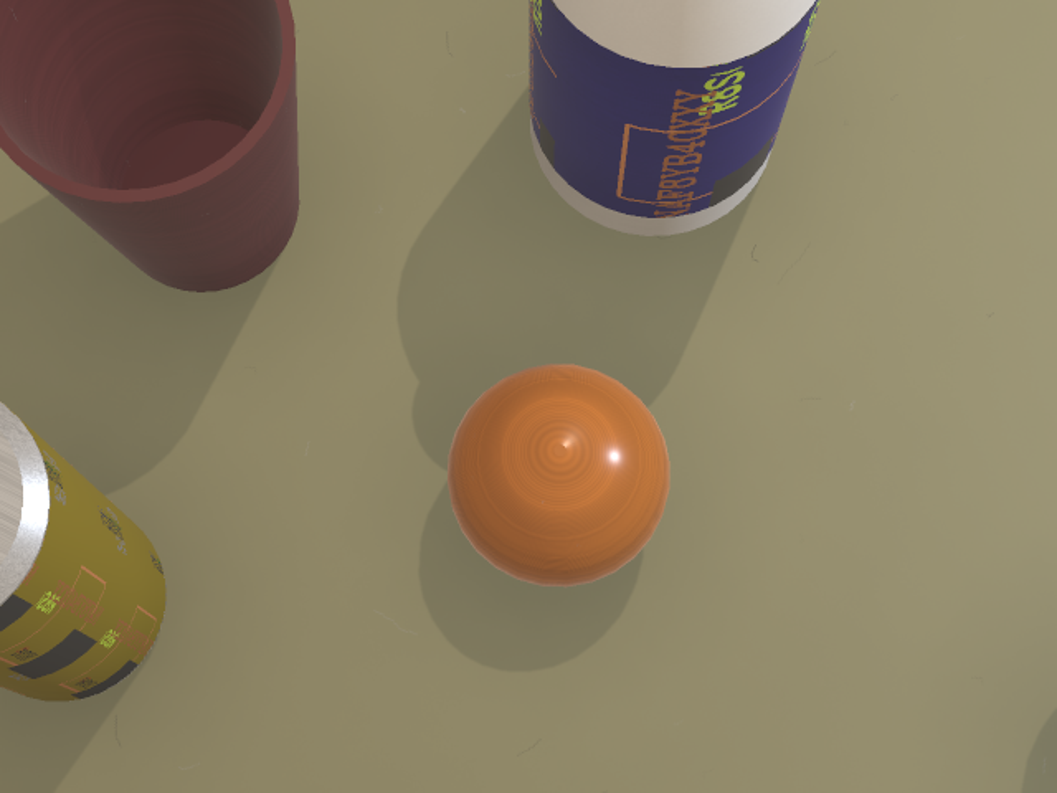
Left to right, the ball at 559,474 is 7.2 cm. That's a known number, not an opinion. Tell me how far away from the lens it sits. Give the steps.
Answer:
Physical size = 7.2 cm (as stated)
Opposite edges: (448, 474), (669, 474)
Size in pixels = 669 − 448 = 221 px
Focal length ≈ 1920 px
Depth = focal length × physical size ÷ size in pixels = 1920 × 7.2 ÷ 221 = 62.6 cm
